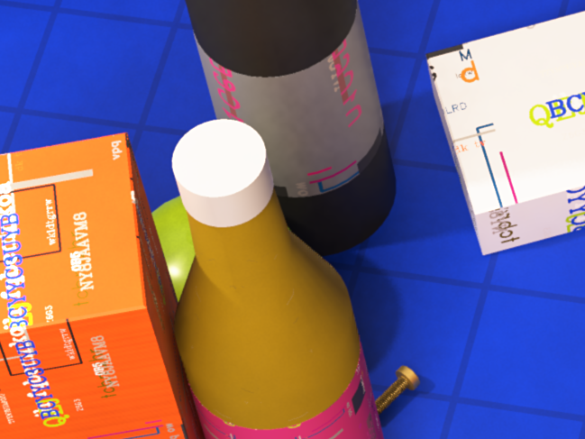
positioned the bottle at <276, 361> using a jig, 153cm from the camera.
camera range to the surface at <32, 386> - 151cm
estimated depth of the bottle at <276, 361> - 153cm
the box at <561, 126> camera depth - 173cm
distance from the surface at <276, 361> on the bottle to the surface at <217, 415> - 4cm
